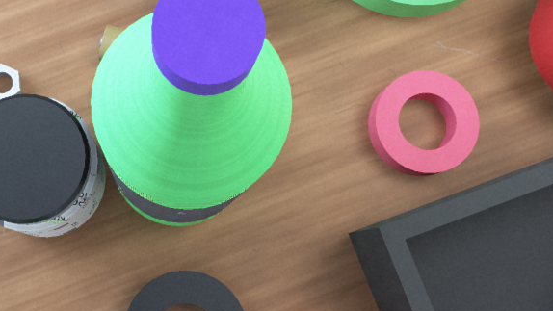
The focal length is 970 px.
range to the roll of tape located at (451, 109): 21.2 inches
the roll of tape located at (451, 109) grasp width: 2.4 inches
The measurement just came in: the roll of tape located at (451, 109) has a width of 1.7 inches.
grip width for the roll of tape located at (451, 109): 1.7 inches
